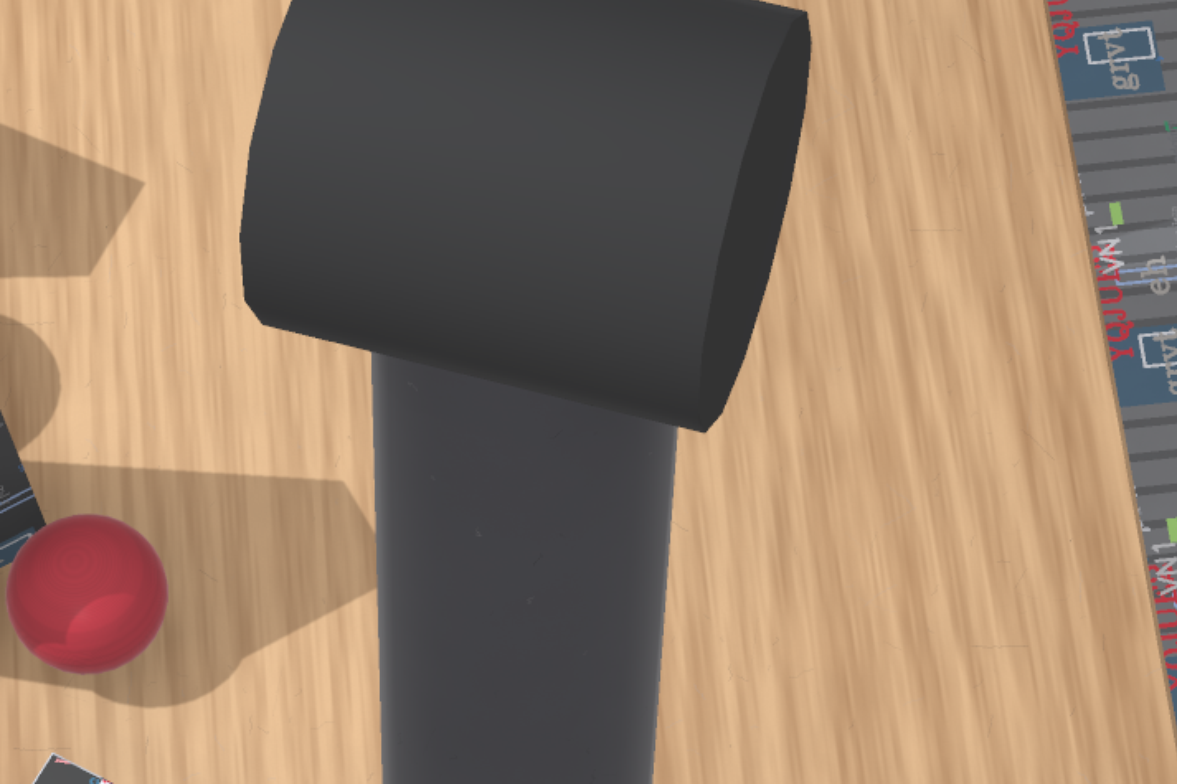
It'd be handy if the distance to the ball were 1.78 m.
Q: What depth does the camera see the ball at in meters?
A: approximately 1.33 m
